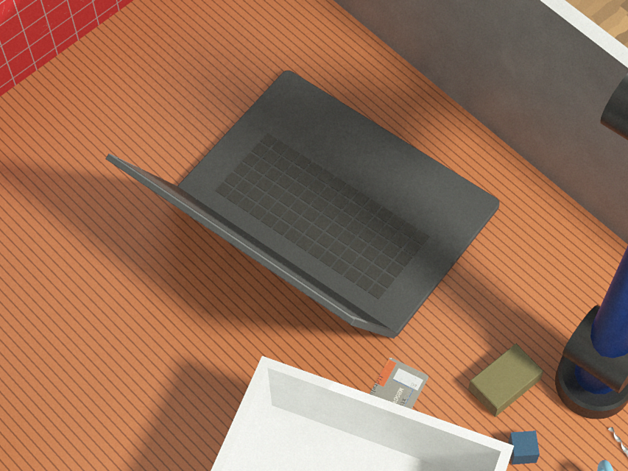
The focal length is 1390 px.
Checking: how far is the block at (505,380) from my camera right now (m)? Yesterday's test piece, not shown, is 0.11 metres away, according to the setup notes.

1.66

